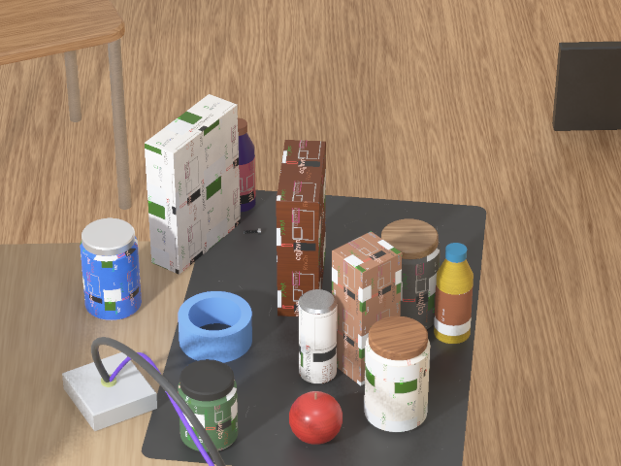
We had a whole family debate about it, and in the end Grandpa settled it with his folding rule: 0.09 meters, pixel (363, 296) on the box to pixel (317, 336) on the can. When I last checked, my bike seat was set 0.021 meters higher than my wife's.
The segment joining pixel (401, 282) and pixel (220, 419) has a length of 0.34 meters.
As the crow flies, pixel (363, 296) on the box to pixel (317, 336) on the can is 0.09 meters.
